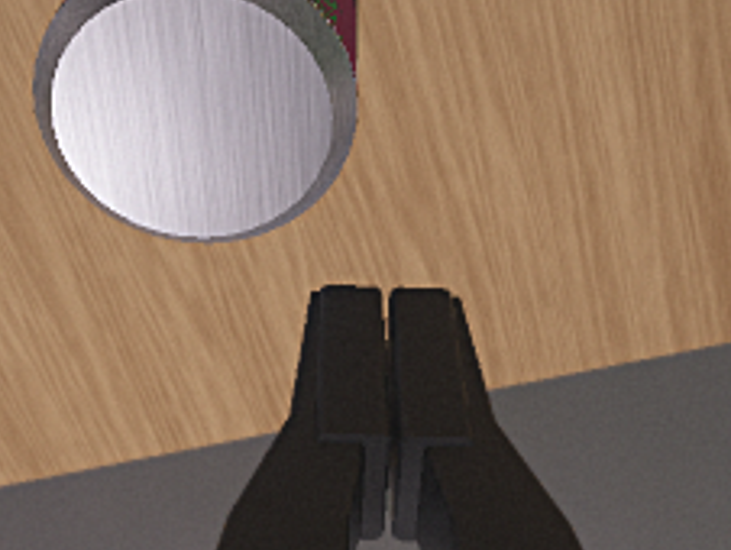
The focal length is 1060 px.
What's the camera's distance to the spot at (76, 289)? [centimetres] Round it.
35
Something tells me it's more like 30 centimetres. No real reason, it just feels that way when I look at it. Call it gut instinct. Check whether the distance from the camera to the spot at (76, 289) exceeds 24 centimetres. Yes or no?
Yes
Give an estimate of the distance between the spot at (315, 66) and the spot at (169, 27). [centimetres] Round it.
2
